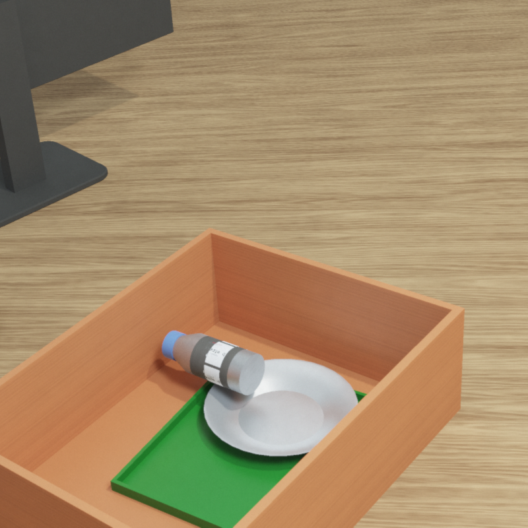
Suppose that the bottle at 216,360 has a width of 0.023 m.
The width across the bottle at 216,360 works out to 0.023 m.
